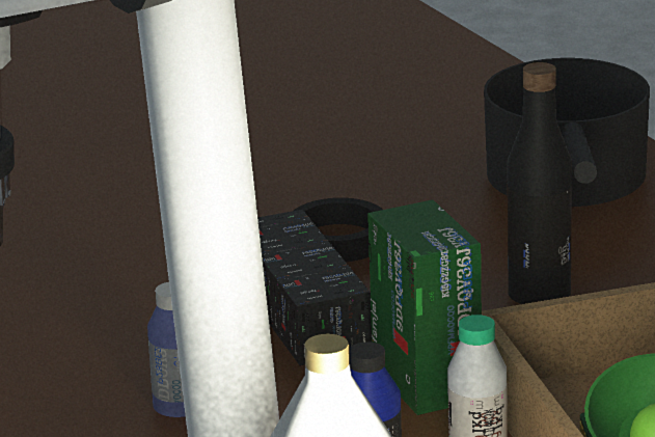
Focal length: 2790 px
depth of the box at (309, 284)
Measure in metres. 2.56 metres
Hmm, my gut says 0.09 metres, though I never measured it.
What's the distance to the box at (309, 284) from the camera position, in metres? 2.56 metres
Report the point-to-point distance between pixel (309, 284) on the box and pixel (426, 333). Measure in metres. 0.17 metres
